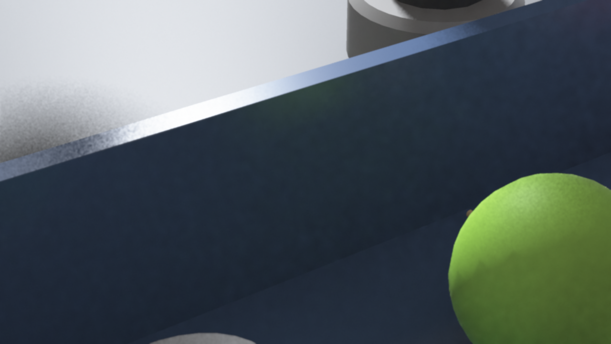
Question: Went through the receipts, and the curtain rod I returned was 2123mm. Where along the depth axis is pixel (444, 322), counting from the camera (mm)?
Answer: approximately 359mm

